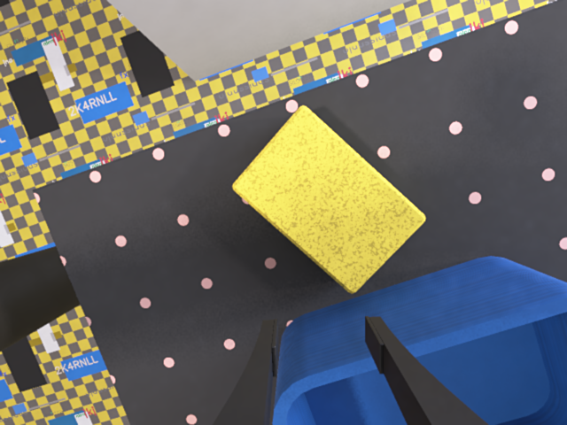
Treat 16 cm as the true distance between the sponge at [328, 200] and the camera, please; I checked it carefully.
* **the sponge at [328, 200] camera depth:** 16 cm.
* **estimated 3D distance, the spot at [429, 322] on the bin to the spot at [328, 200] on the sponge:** 7 cm.
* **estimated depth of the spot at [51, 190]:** 19 cm.
